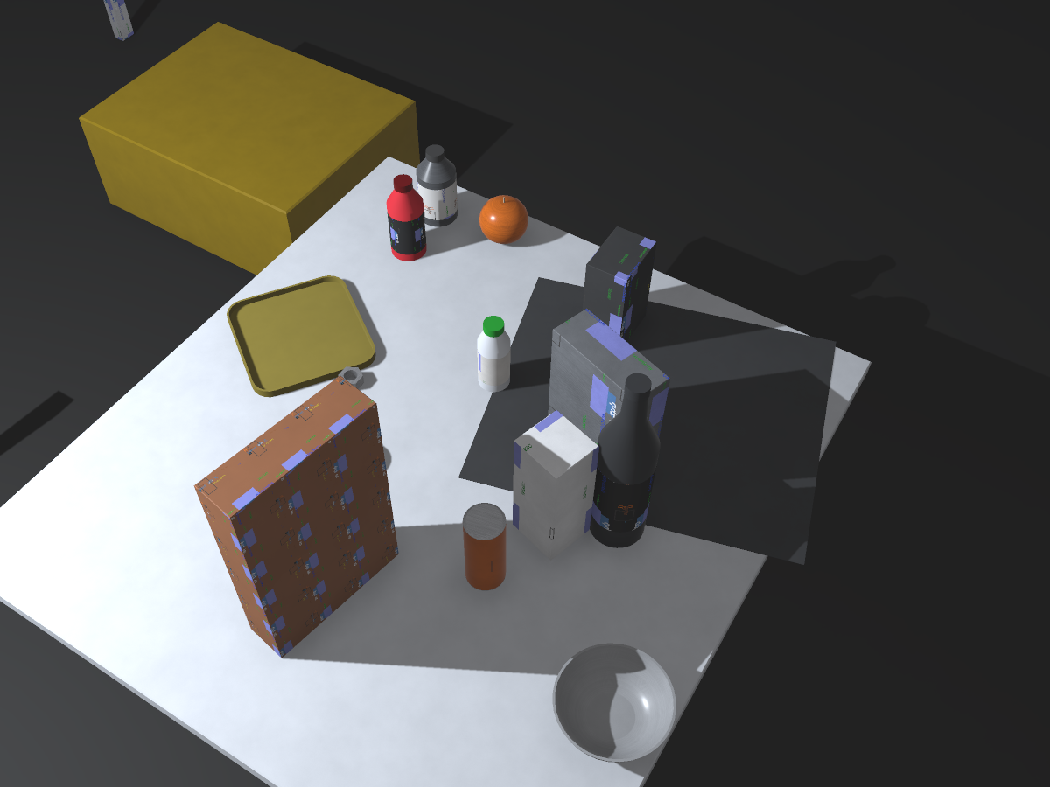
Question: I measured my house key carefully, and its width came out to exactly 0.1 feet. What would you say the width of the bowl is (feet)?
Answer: 0.5 feet

